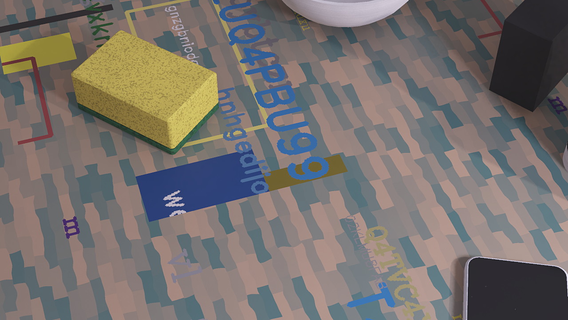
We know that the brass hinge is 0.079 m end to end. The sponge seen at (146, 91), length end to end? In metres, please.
0.104 m
